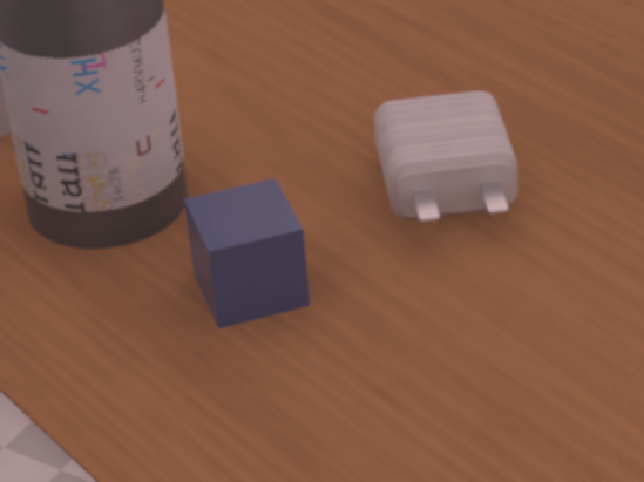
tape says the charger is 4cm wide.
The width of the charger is 4cm.
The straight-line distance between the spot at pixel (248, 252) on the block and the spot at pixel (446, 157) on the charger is 8cm.
